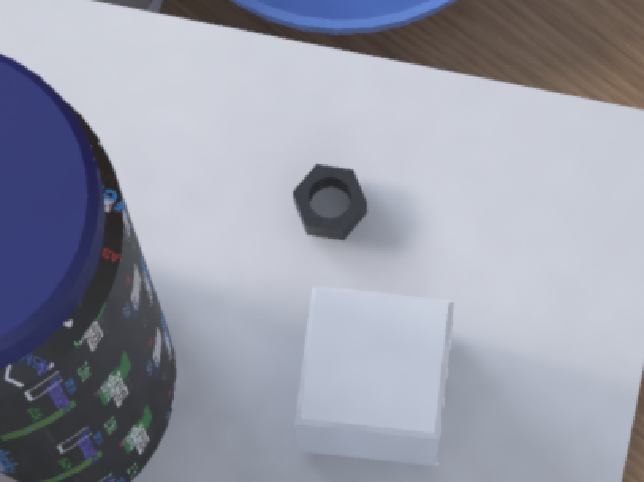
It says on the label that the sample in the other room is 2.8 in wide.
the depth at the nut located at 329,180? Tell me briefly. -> About 25.7 in from the camera.
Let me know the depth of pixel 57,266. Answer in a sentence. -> Its depth is about 19.5 in.
